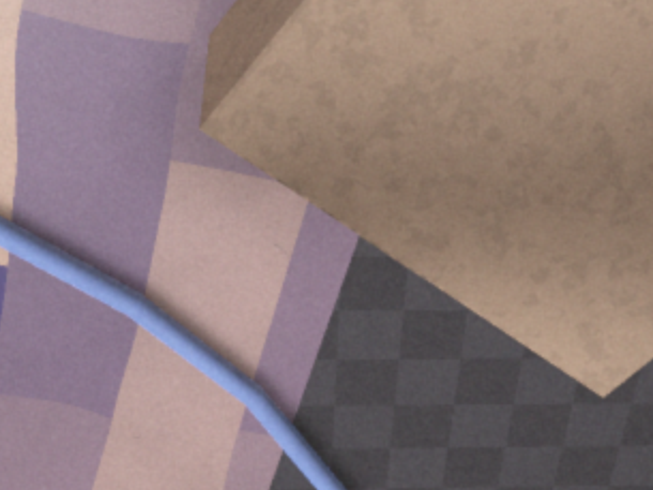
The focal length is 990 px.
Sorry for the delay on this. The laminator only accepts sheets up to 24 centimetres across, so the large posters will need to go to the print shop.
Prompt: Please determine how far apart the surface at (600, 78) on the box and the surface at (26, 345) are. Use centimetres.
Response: 14.3

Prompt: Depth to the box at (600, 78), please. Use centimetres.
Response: 15.4

